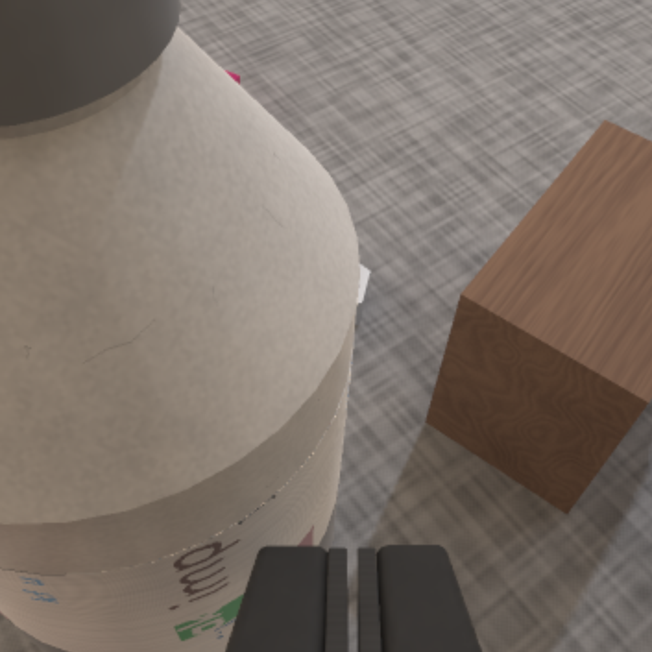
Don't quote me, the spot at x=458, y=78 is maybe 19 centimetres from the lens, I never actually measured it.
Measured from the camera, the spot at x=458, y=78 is 28 centimetres away.
